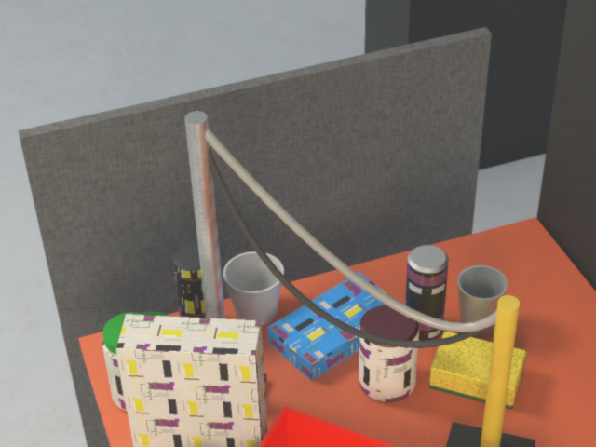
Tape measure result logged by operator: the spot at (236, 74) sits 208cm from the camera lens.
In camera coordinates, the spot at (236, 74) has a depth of 208cm.
